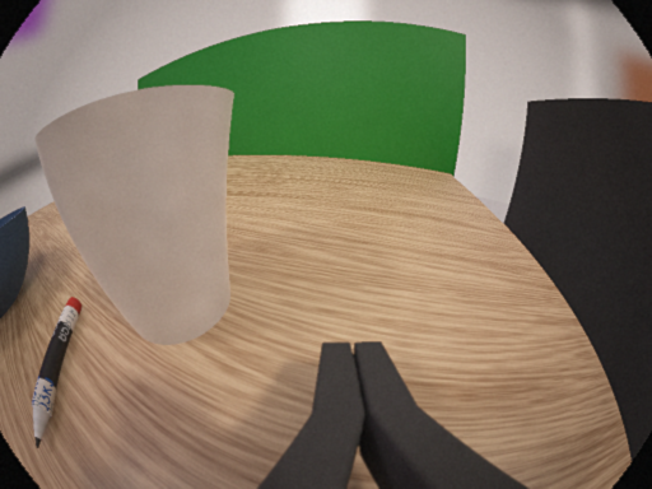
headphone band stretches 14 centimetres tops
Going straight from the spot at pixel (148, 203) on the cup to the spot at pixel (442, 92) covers 59.7 centimetres.
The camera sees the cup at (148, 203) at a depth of 5.5 centimetres.
